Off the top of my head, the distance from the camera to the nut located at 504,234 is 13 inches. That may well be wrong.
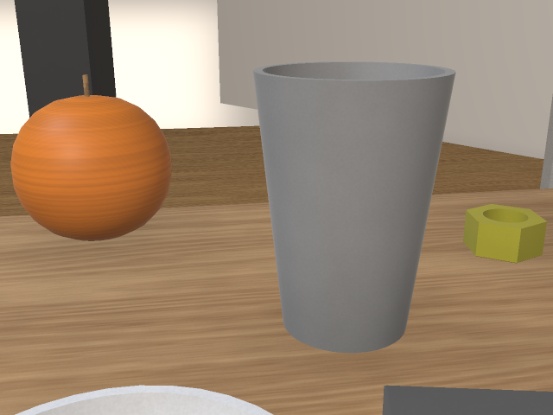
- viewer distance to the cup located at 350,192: 7 inches
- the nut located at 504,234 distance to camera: 11 inches
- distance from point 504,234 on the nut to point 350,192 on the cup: 5 inches
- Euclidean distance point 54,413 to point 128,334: 3 inches
